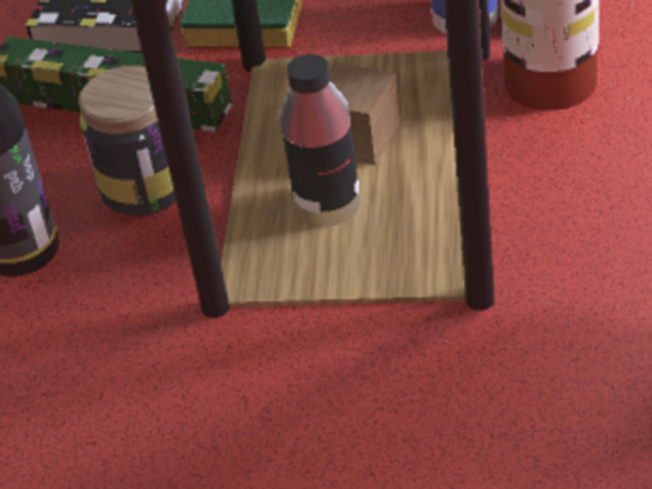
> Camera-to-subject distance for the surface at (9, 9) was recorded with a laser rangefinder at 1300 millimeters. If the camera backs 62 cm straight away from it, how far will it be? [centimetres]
192
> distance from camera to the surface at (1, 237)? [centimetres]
104.4
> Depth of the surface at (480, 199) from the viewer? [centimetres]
93.6
